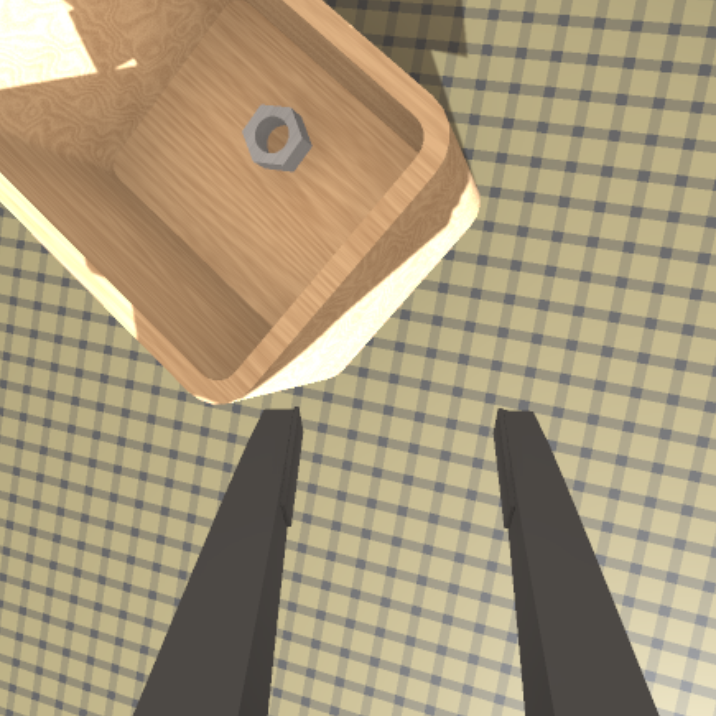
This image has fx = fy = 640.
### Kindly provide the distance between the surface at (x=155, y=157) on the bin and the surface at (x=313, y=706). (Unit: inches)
Just about 8.4 inches.

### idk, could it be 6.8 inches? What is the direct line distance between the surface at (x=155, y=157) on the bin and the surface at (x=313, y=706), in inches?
Straight line: 8.4 inches.

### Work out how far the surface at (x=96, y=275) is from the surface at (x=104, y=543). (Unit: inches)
5.4 inches

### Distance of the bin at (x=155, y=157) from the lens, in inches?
About 9.6 inches.

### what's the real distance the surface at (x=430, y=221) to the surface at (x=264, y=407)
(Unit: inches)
It's about 4.1 inches.

